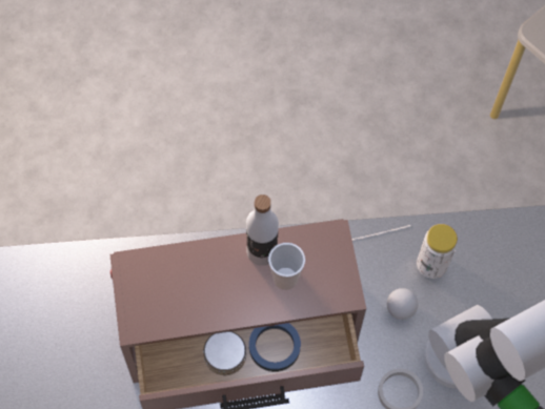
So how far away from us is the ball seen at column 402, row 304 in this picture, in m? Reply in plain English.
About 2.38m.
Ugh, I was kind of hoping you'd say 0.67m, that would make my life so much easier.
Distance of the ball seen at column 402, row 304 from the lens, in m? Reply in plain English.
Around 2.38m.
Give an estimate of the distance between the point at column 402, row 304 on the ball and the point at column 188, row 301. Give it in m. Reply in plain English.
Close to 0.48m.
